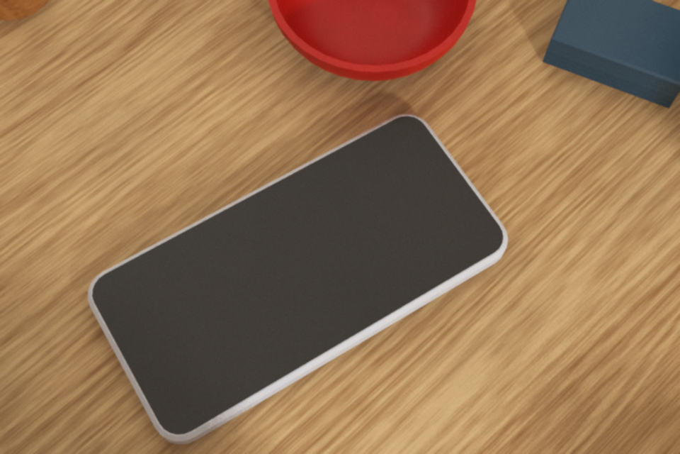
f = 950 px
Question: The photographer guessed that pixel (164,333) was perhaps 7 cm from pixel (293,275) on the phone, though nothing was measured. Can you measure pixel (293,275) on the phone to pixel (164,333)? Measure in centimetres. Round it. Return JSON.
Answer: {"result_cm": 5}

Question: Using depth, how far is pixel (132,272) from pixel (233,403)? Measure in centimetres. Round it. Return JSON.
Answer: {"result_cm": 6}

